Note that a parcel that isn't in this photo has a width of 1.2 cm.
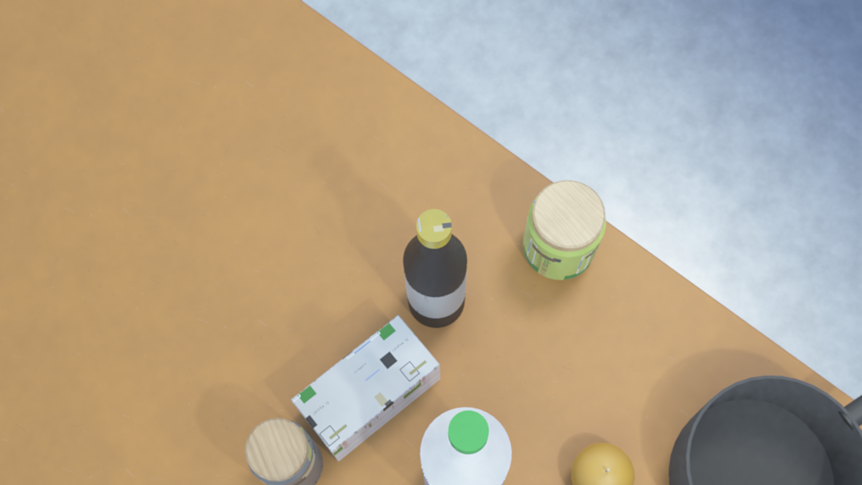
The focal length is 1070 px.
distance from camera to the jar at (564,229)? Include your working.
True size ≈ 7.4 cm
Edges: (527, 221), (601, 238)
Size in the image = √((601 − 527)² + (238 − 221)²) = 76 px
Depth = focal length × true size / size in the image = 1070 × 7.4 / 76 = 104.2 cm
